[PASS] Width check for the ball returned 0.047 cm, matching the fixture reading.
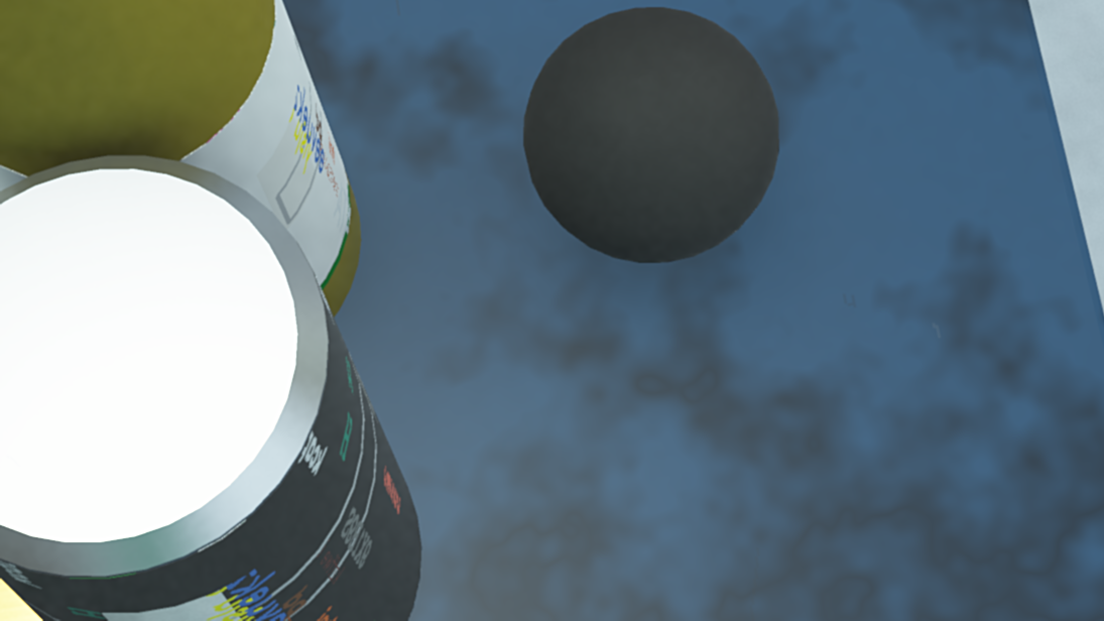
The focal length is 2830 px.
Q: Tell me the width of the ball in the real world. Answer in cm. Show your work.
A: 0.047 cm can't be right, so I'll go by the picture.
Depth ≈ 52.1 cm
Opposite edges: (523, 135), (778, 135)
Apparent span = 778 − 523 = 255 px
Actual span = depth × apparent span ÷ focal length = 52.1 × 255 ÷ 2830 = 4.7 cm
